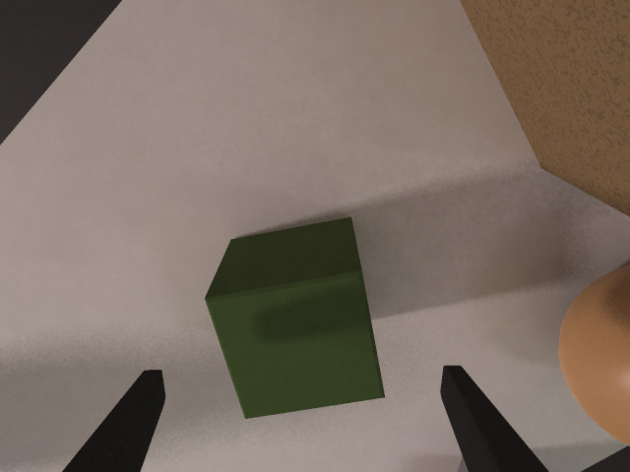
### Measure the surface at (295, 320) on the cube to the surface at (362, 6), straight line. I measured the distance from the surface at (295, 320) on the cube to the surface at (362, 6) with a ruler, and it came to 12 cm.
It's 12 cm.

